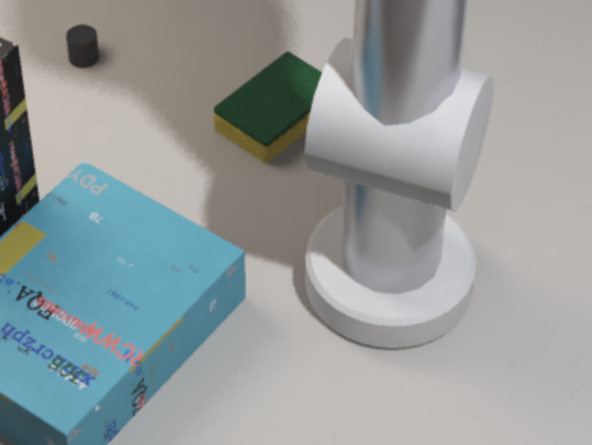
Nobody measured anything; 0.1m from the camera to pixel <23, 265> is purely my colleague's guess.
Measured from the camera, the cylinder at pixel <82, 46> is 1.61m away.
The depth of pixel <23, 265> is 1.4m.
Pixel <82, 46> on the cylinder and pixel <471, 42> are 0.34m apart.
